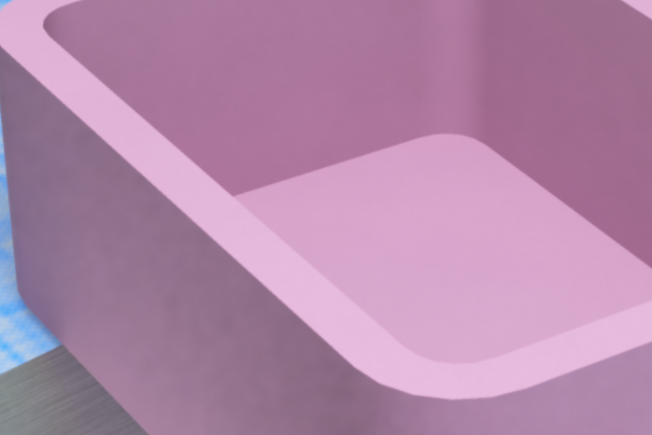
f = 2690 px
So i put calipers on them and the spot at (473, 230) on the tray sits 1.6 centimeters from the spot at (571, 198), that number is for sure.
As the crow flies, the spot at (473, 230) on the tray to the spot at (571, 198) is 1.6 centimeters.
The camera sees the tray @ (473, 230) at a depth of 39.4 centimeters.
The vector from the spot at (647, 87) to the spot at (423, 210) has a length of 4.4 centimeters.
